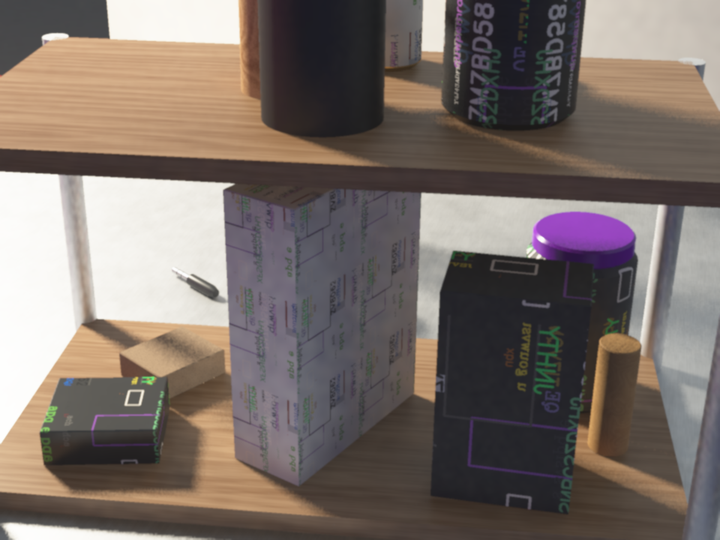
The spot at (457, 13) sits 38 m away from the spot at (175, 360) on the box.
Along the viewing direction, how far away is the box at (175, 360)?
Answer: 92.3 cm.
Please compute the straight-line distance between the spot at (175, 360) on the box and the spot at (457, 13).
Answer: It looks closer to 37.7 cm, so I'd double-check that 38 m.
